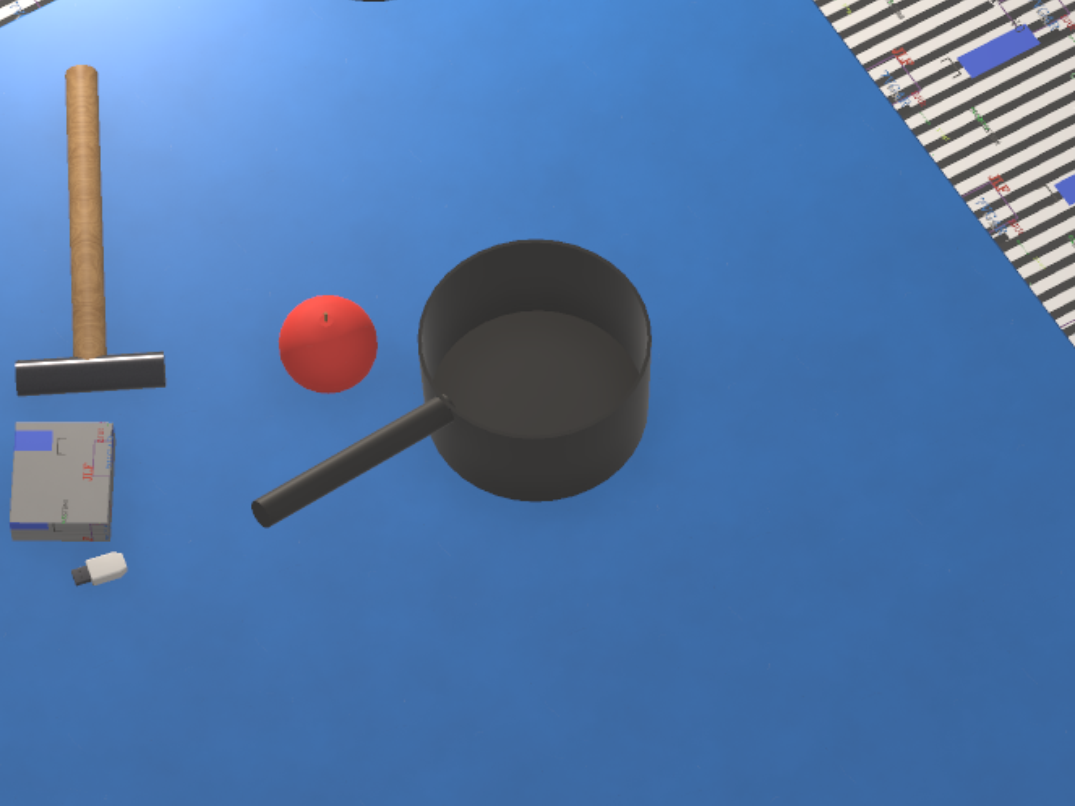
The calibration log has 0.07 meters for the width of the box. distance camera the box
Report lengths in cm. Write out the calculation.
Physical size = 7.0 cm (as stated)
Edge pixels: (12, 482), (112, 482)
Apparent size = 112 - 12 = 100 px
Focal length ~ 6340 px
Depth = focal length * physical size / apparent size = 6340 * 7.0 / 100 = 443.8 cm
